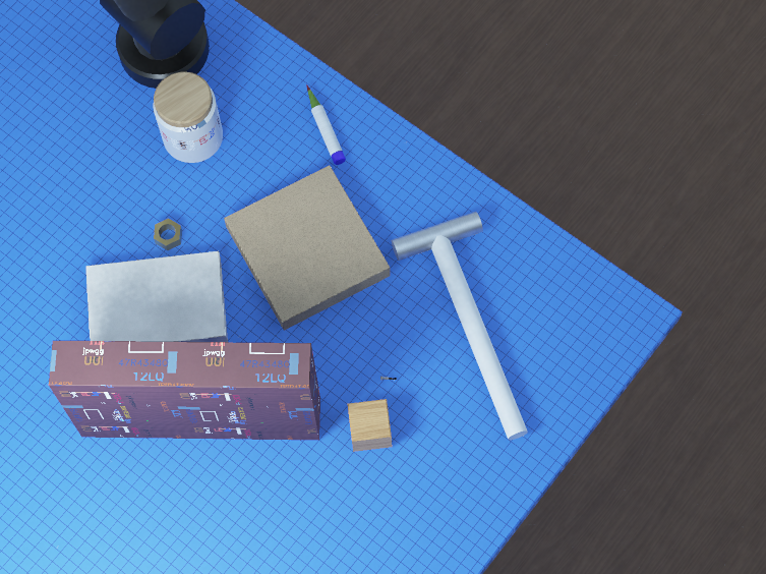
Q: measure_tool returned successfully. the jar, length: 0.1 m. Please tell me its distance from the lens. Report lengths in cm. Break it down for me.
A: Actual size = 10.0 cm, as given
Endpoints: (174, 73), (201, 159)
Apparent size = √((201 - 174)² + (159 - 73)²) = 90 px
Focal length ≈ 1720 px
Depth = focal length × actual size / apparent size = 1720 × 10.0 / 90 = 191.1 cm
